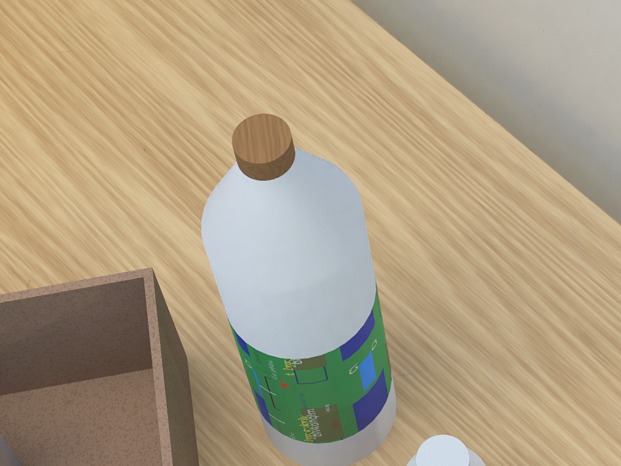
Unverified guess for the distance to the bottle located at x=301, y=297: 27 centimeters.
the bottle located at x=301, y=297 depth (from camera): 92.5 centimeters
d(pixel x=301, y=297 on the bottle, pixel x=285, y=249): 3.3 centimeters
